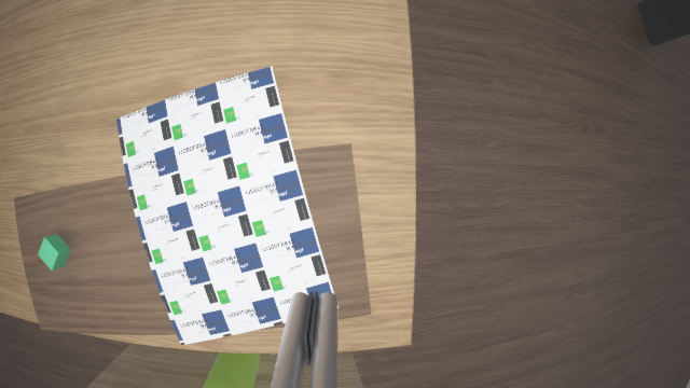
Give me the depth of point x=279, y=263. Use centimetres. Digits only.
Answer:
35.7
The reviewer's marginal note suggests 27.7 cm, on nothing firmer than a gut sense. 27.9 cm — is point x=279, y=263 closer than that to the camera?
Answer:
no
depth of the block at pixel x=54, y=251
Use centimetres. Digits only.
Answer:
28.8
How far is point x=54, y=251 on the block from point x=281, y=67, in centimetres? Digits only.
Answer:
37.7
